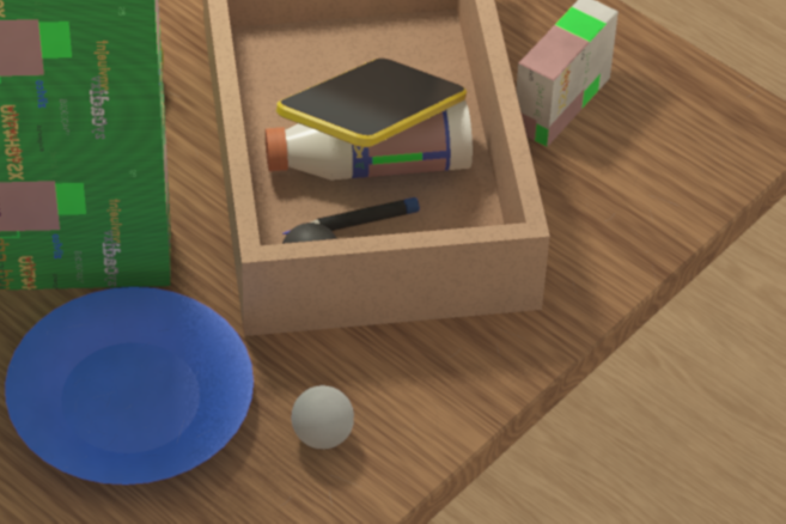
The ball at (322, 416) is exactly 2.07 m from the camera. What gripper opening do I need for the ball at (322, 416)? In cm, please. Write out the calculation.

Depth = 207.0 cm, as given
Endpoints: (292, 417), (353, 417)
Size in the image = 353 − 292 = 61 px
Focal length ≈ 2620 px
Real size = depth × size in the image / focal length = 207.0 × 61 / 2620 = 4.8 cm
